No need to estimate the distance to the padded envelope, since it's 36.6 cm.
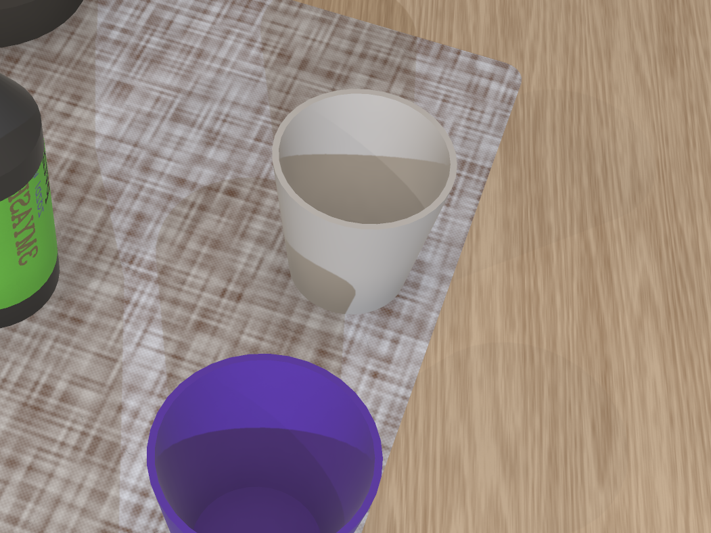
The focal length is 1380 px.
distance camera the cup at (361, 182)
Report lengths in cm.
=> 67.4 cm.
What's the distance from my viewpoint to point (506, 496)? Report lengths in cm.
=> 61.2 cm.
